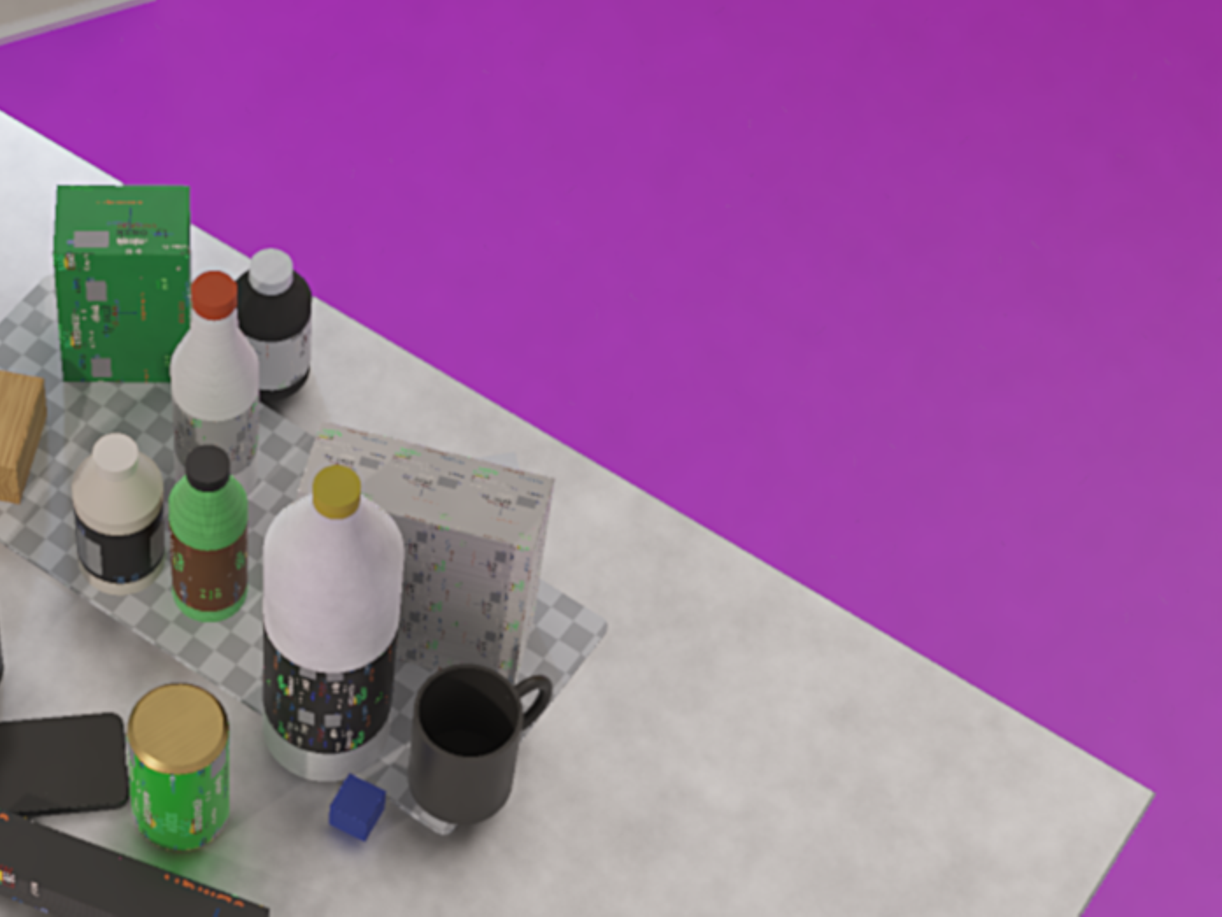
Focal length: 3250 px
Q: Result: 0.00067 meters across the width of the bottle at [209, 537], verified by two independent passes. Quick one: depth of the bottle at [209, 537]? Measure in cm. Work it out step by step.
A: 0.00067 meters can't be right, so I'll go by the picture.
Actual size ≈ 5.2 cm
Edge pixels: (170, 533), (248, 533)
Apparent size = 248 − 170 = 78 px
Depth = focal length × actual size / apparent size = 3250 × 5.2 / 78 = 216.7 cm
